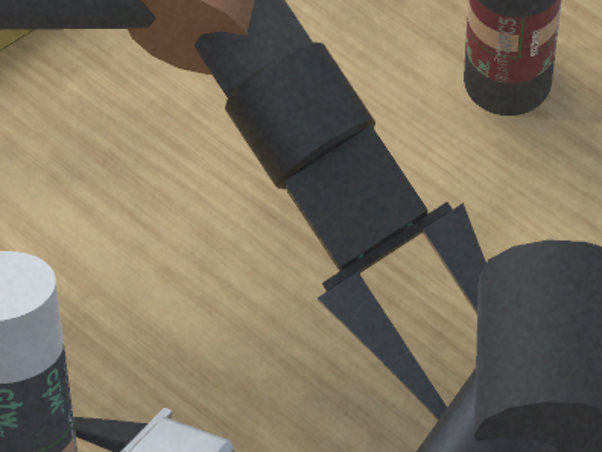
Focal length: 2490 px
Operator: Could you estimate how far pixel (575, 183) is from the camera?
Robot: 165 cm
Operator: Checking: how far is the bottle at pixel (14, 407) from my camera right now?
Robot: 128 cm
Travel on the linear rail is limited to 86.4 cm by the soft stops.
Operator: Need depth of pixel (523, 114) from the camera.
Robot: 167.8 cm
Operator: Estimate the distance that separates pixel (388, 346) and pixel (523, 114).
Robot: 29.1 cm
